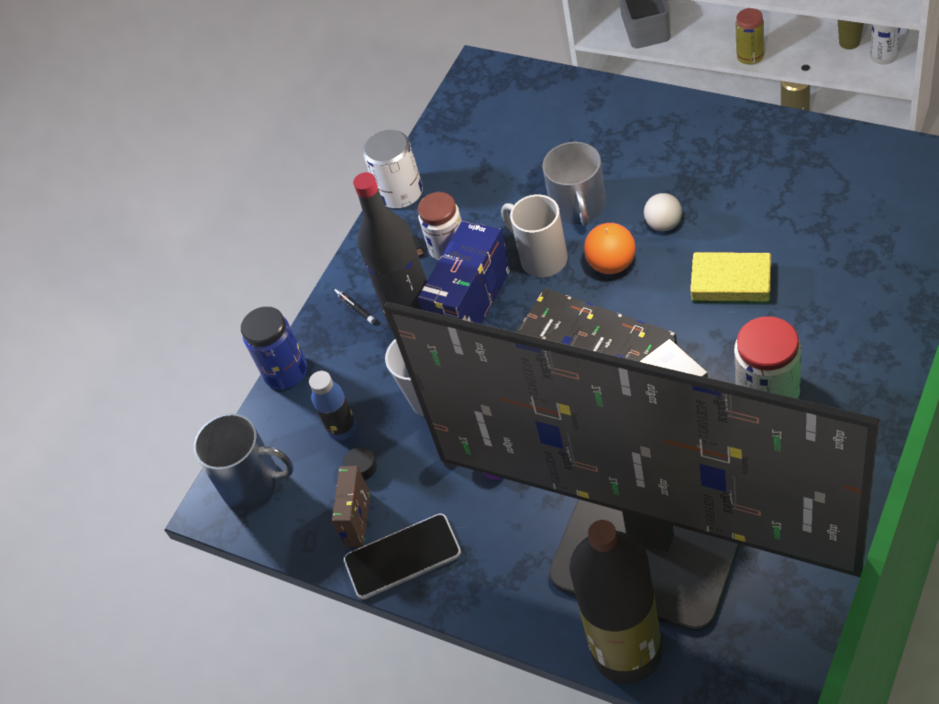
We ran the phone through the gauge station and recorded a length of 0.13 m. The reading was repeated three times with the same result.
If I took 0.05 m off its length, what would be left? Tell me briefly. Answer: It works out to 0.08 m.
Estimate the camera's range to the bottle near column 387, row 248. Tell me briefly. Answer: 1.7 m from the camera.
